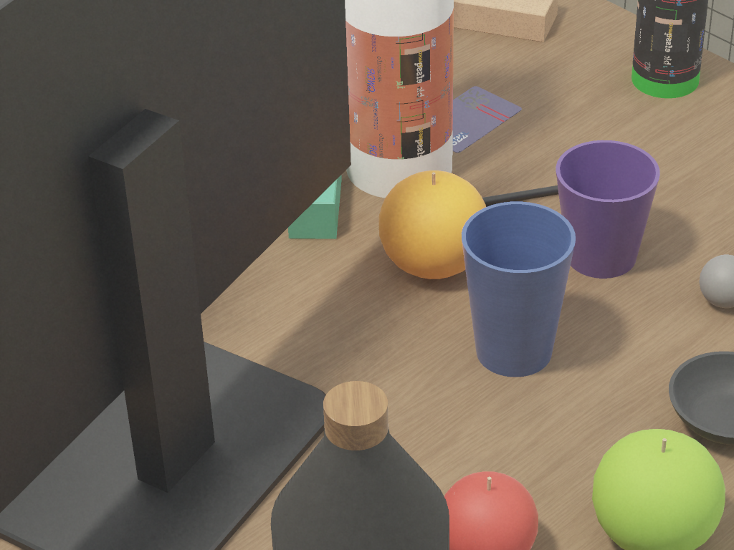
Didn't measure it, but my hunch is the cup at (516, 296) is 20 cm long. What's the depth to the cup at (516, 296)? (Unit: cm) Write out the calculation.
Actual size: about 12.4 cm
Edge pixels: (490, 370), (525, 202)
Size in pixels = sqrt((525 - 490)^2 + (370 - 202)^2) = 172 px
Focal length: about 1810 px
Depth = focal length * actual size / size in pixels = 1810 * 12.4 / 172 = 130.5 cm
